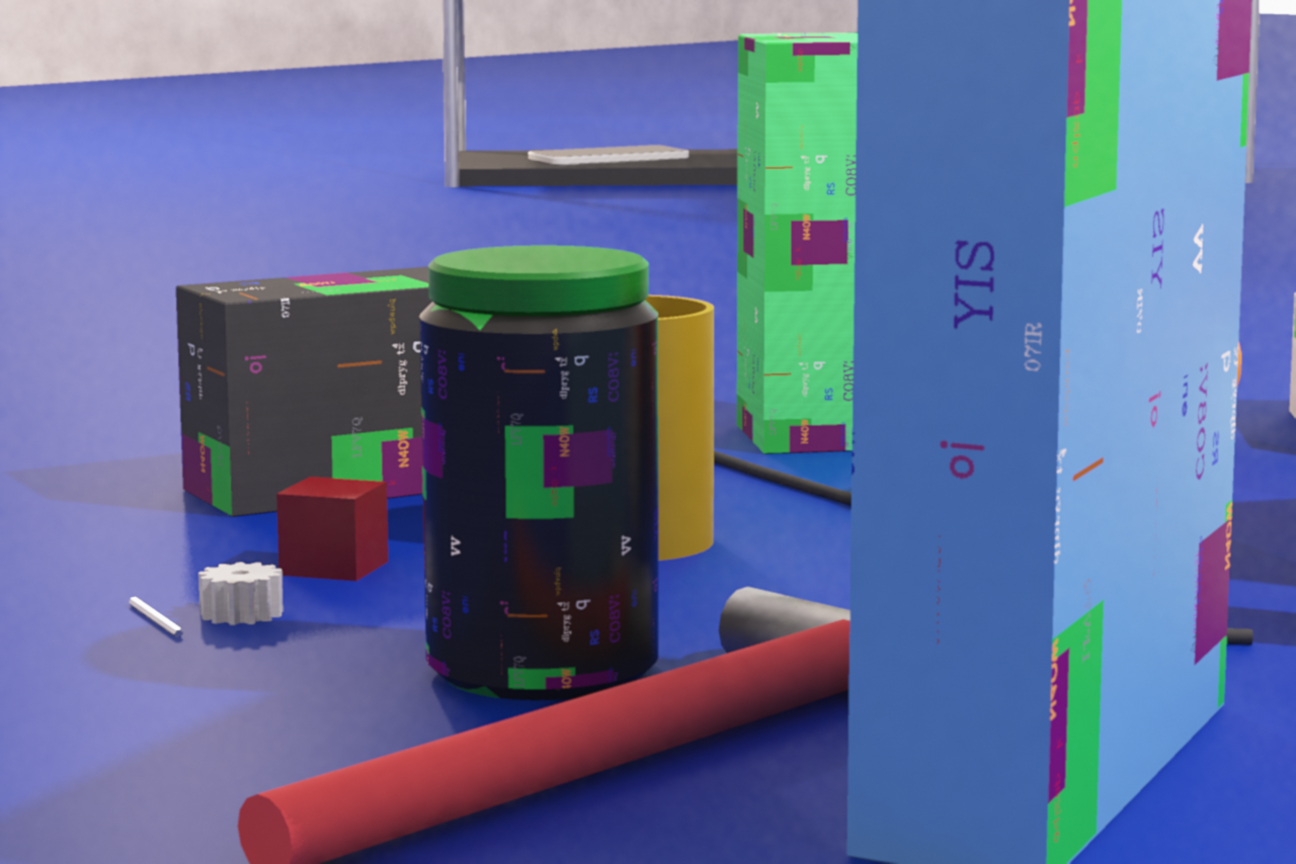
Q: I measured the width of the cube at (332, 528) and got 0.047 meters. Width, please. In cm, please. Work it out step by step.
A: Real size = 4.7 cm (from the question)
So the width is 4.7 cm.
